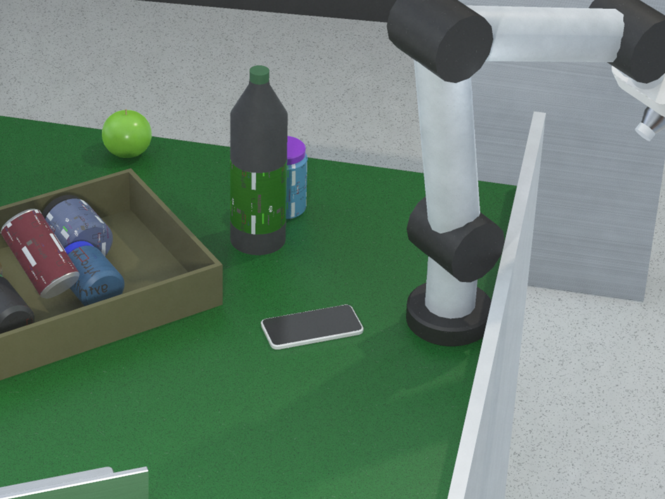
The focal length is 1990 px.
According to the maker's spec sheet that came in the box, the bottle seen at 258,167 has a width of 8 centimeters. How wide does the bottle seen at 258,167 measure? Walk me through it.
Actual span ≈ 8.0 cm, as given
There's nothing to calculate: the width is 8.0 cm.
